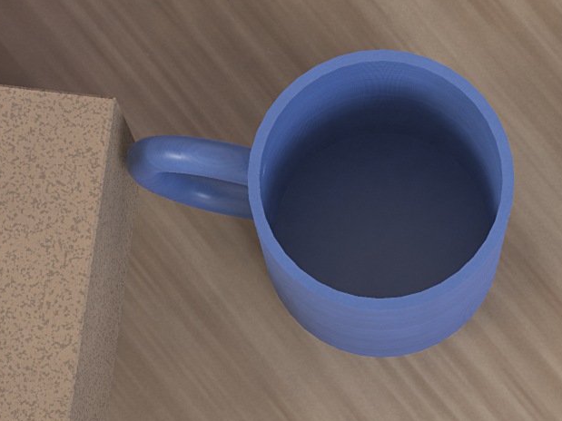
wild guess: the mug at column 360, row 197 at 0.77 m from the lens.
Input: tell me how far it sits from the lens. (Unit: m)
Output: roughly 0.717 metres
